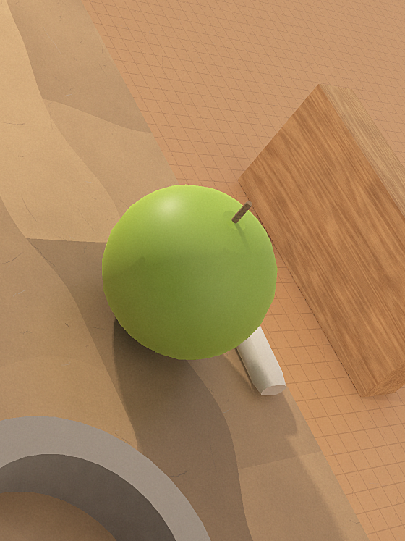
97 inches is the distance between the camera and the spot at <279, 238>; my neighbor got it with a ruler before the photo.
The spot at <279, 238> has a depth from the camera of 97 inches.
